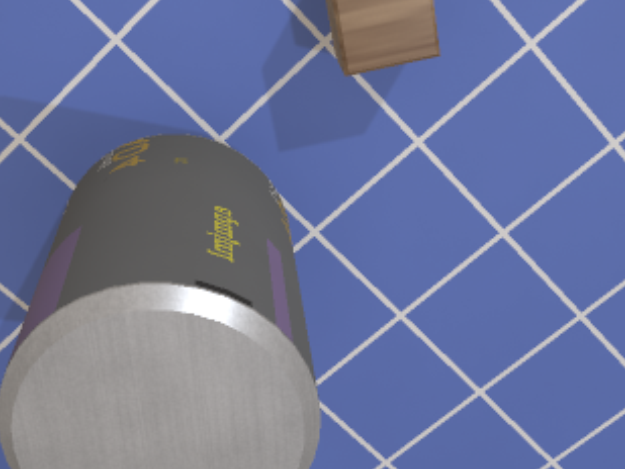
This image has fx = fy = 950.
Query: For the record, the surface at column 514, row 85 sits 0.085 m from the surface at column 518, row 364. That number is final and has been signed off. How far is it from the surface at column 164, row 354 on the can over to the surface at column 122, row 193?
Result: 0.054 m.
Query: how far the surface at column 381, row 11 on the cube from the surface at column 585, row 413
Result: 0.147 m.
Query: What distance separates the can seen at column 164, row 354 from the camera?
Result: 0.169 m.
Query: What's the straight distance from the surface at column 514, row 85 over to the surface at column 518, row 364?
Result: 0.085 m.
